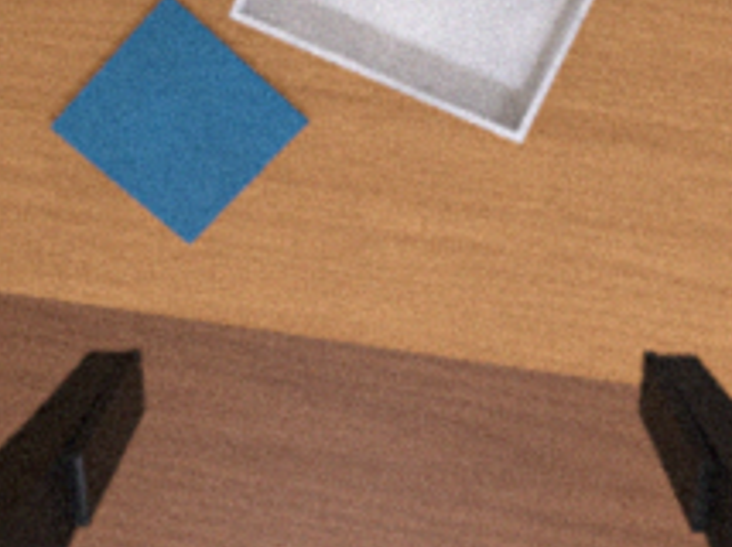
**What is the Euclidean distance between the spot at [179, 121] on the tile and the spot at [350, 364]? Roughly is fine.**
6 in

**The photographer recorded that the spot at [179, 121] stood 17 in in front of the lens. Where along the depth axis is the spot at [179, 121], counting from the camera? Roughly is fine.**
17 in

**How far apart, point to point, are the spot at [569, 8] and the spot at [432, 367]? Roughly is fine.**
8 in

